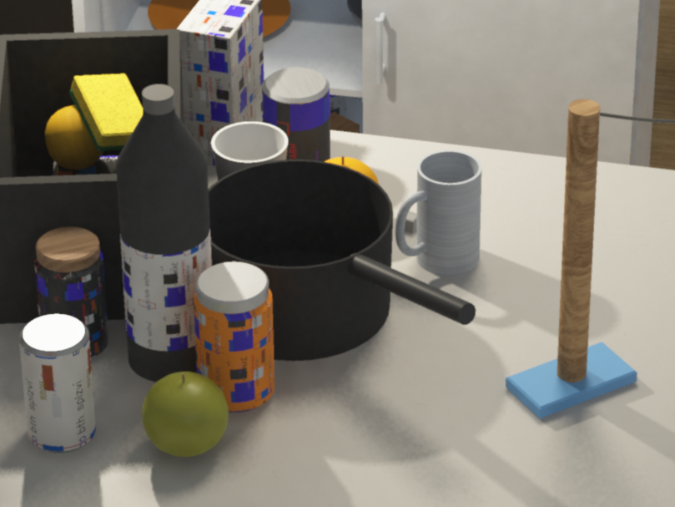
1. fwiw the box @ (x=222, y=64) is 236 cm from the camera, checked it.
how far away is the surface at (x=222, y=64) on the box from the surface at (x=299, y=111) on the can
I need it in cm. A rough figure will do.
About 8 cm
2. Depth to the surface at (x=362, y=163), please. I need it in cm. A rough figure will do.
About 232 cm
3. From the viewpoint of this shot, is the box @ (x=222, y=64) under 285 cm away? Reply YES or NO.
YES
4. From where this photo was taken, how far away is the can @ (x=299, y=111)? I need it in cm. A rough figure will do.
About 235 cm
